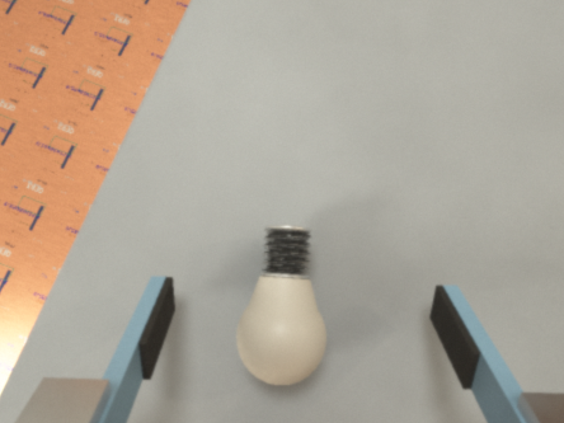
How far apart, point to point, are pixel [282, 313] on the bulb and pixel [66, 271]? 83 mm
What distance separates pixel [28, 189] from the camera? 1041 mm
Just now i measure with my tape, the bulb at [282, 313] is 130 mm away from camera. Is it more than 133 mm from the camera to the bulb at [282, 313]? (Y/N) N
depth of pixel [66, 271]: 154 mm
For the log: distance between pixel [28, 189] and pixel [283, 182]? 1032 mm
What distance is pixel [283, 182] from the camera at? 162 mm
